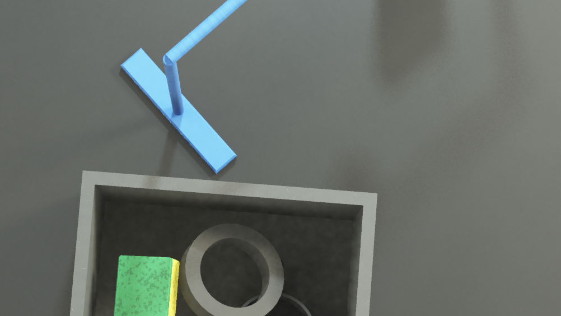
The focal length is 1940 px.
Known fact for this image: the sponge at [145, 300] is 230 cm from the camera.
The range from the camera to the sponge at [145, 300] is 230 cm.
